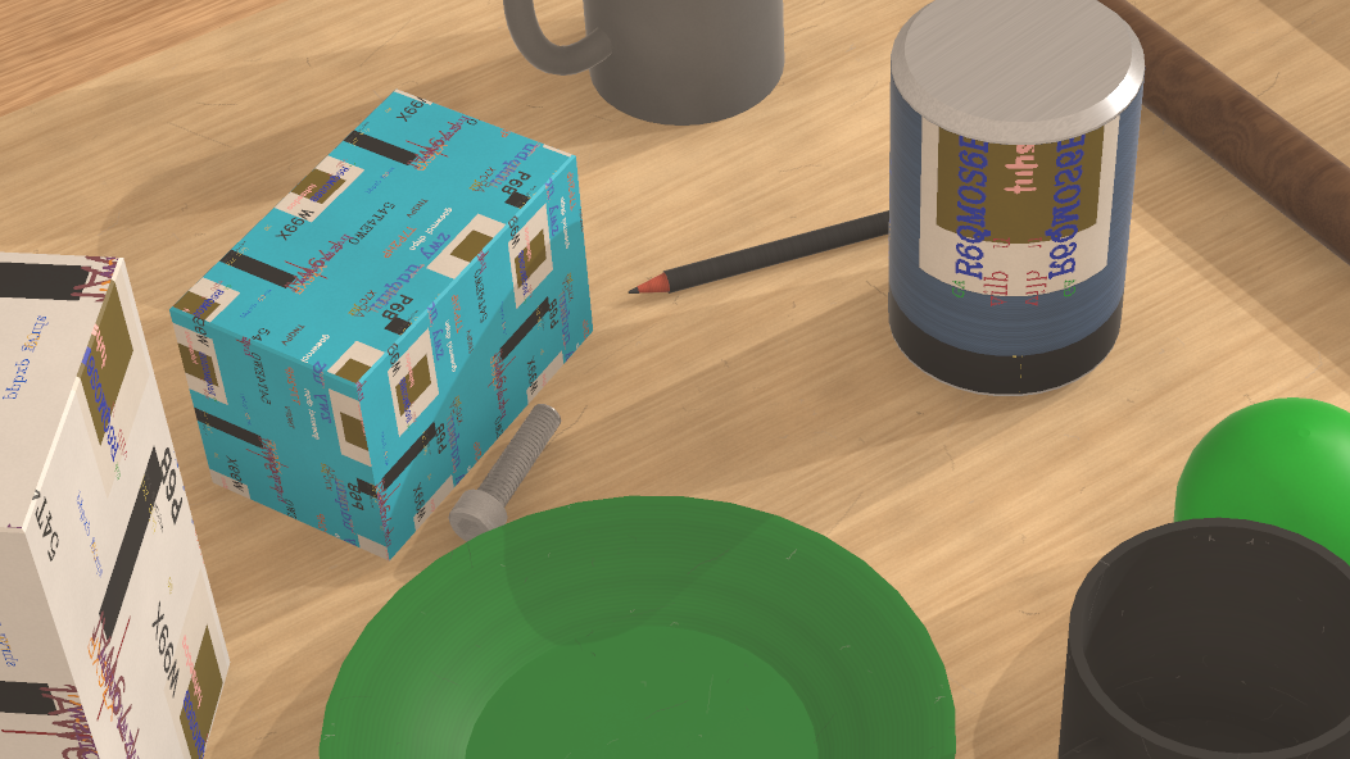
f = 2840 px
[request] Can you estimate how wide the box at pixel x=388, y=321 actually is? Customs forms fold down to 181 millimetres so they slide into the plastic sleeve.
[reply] 98 millimetres
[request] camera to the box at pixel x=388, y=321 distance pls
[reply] 807 millimetres
